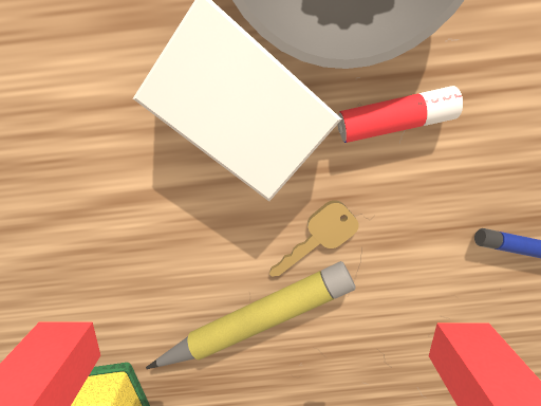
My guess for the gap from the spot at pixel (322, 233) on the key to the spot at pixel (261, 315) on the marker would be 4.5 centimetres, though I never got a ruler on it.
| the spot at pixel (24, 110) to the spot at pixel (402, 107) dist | 16.7 centimetres |
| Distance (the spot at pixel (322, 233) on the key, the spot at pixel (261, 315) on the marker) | 5.6 centimetres |
